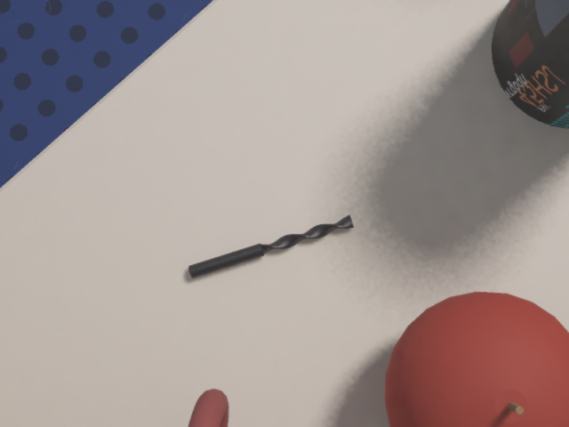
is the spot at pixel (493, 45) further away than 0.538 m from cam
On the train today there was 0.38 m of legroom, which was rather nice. No.
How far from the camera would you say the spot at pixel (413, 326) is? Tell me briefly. The depth is 0.302 m.
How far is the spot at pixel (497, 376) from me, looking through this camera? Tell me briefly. Depth: 0.273 m.
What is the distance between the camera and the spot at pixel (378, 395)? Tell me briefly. 0.34 m, roughly.
